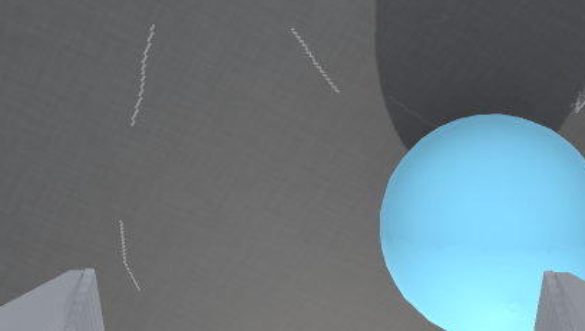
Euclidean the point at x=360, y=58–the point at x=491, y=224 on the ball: 2 inches
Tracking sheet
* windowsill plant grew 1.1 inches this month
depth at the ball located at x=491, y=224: 8 inches
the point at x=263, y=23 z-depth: 9 inches
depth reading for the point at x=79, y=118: 10 inches
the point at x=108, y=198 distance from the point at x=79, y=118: 1 inch
